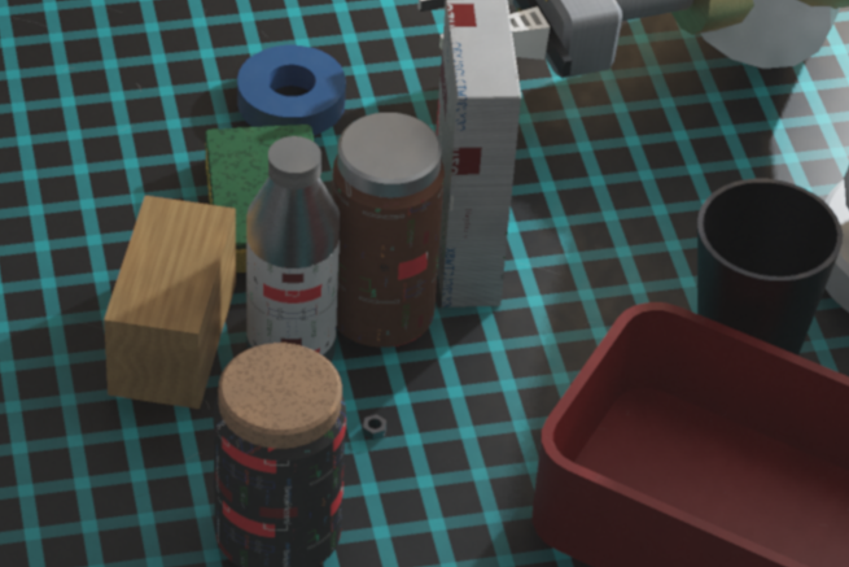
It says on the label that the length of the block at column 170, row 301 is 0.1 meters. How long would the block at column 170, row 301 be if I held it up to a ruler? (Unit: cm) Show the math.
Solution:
True span: about 10.0 cm (from the question)
Answer: 10.0 cm
